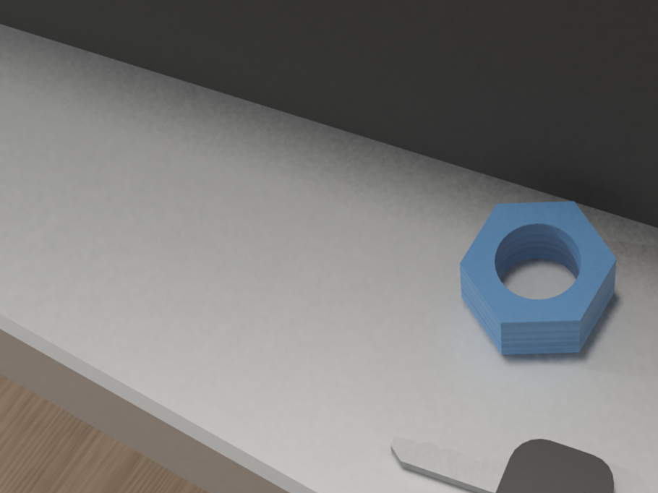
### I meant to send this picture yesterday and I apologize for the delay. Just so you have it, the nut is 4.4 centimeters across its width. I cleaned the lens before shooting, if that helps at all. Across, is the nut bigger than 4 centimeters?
yes

